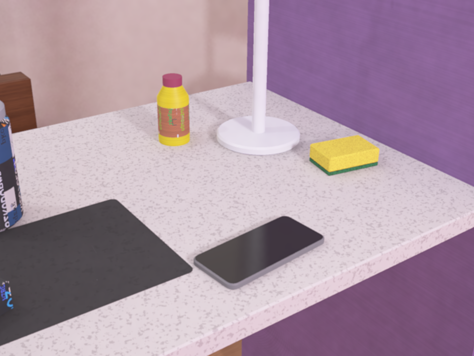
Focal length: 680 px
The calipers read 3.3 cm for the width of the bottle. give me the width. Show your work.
Real span = 3.3 cm (from the question)
So the width is 3.3 cm.
